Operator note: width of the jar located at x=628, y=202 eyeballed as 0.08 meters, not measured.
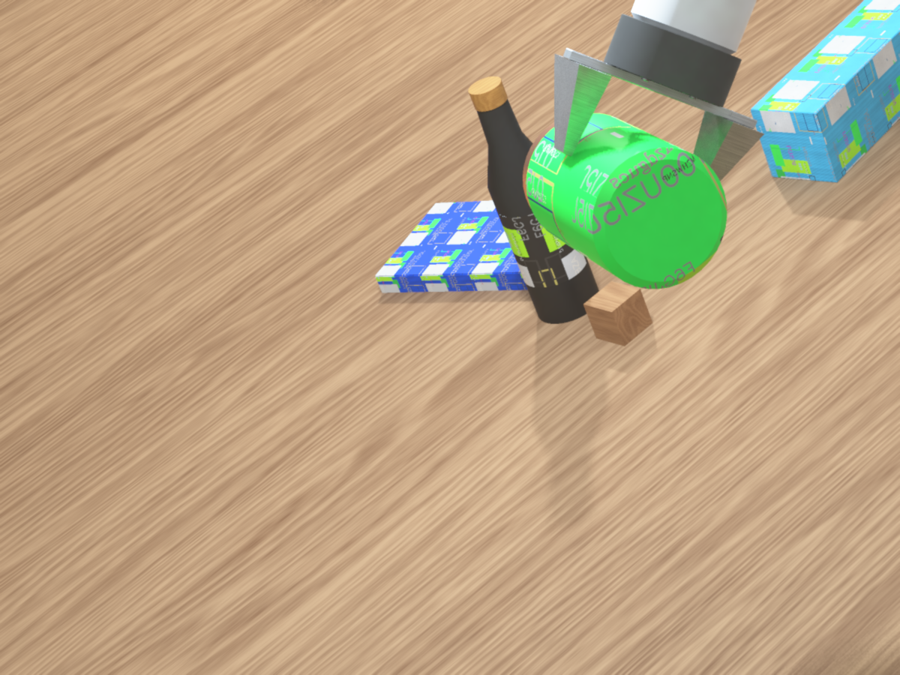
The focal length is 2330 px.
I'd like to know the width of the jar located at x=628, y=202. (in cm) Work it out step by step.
Depth ≈ 140.1 cm
Opposite edges: (592, 261), (654, 136)
Span in the image = √((654 − 592)² + (261 − 136)²) = 140 px
Physical span = depth × span in the image / focal length = 140.1 × 140 / 2330 = 8.4 cm
